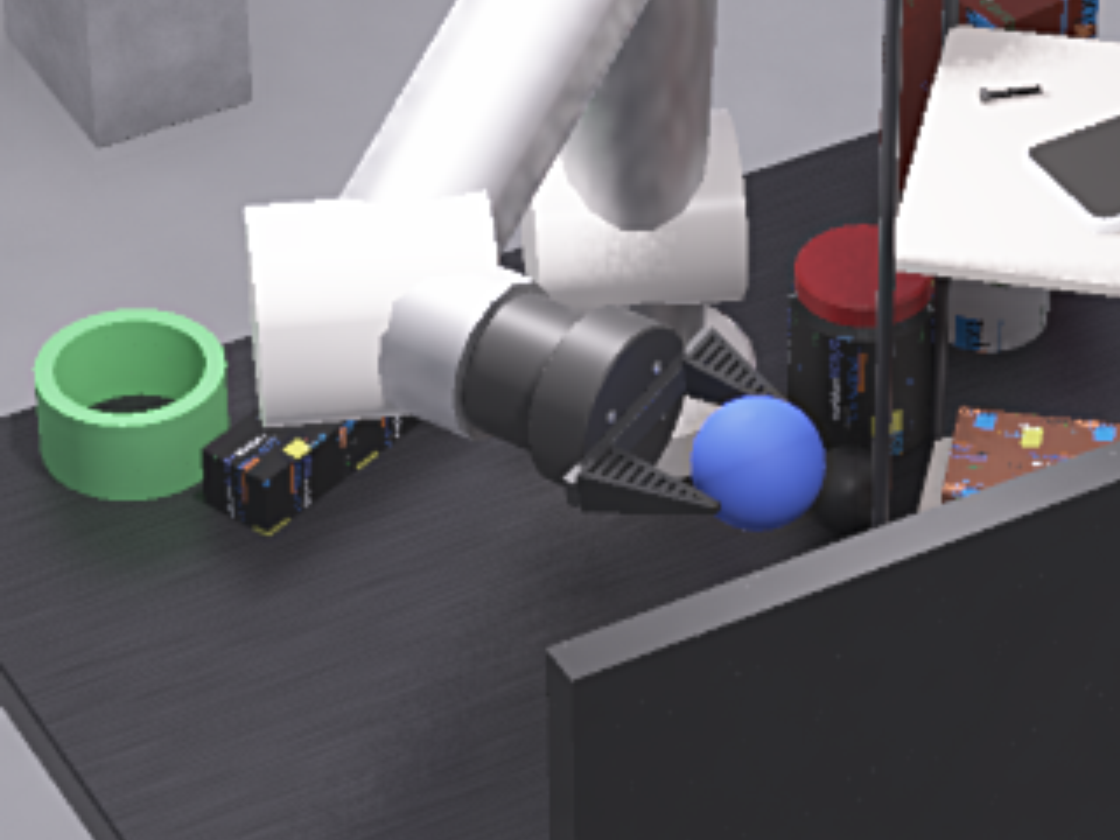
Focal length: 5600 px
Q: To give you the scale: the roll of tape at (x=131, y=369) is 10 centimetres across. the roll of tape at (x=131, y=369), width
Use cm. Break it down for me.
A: Physical size ≈ 10.0 cm (as stated)
Answer: 10.0 cm
